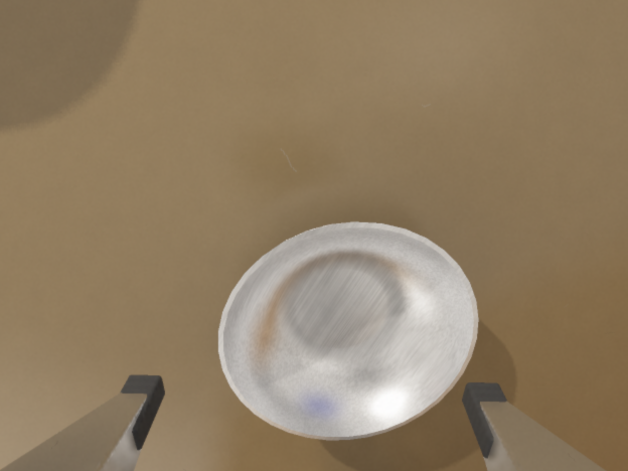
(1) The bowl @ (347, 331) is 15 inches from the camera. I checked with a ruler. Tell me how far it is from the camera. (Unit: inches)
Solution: 15 inches
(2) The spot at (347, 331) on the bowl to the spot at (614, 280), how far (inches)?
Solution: 10.5 inches
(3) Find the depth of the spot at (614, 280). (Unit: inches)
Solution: 15.3 inches
